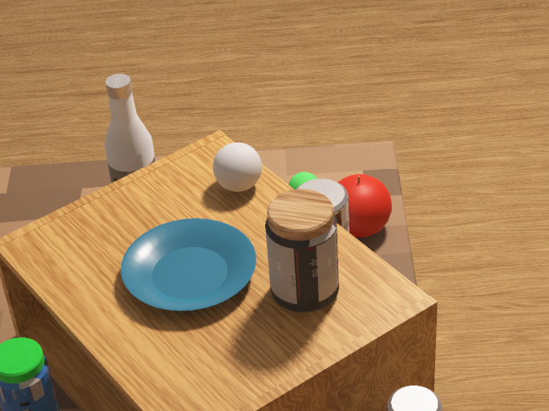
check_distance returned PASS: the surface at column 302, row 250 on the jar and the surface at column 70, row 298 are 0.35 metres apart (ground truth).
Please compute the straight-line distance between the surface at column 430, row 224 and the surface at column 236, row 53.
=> Straight line: 1.03 metres.
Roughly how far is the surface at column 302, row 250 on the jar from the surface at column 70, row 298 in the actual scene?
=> Based on your figure, 0.35 metres.
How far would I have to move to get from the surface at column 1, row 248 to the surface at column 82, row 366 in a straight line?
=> It comes to 0.22 metres.
